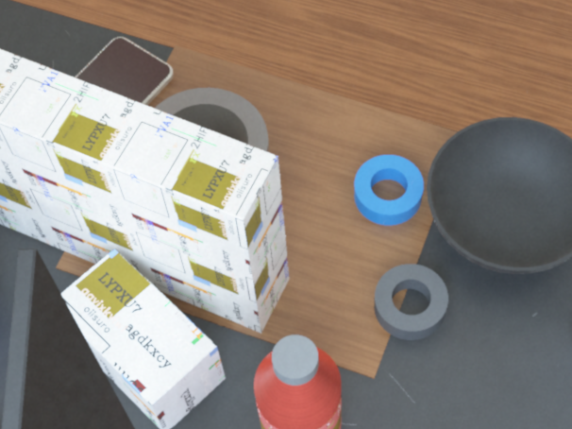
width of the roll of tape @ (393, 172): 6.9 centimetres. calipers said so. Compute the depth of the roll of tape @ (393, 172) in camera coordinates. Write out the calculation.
True size ≈ 6.9 cm (as stated)
Edges: (354, 190), (422, 190)
Size in the image = 422 - 354 = 68 px
Focal length ≈ 1090 px
Distance from the camera = focal length × true size / size in the image = 1090 × 6.9 / 68 = 110.6 cm
